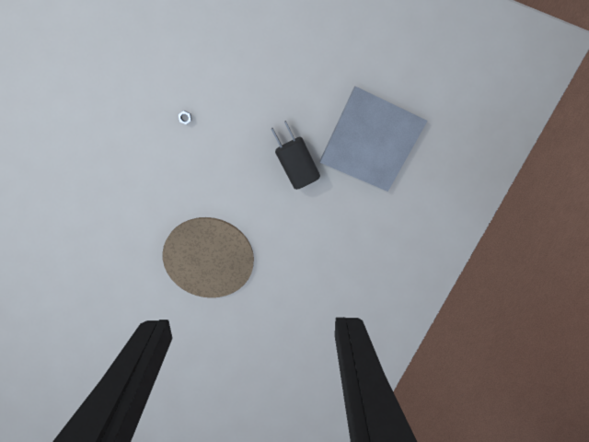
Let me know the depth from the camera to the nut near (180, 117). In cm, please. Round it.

31

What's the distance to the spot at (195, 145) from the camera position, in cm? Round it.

32

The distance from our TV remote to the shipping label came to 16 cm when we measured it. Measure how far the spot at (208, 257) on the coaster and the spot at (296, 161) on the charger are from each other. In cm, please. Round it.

13

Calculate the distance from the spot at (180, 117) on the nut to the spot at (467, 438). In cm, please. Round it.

163

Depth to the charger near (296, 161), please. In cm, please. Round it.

31

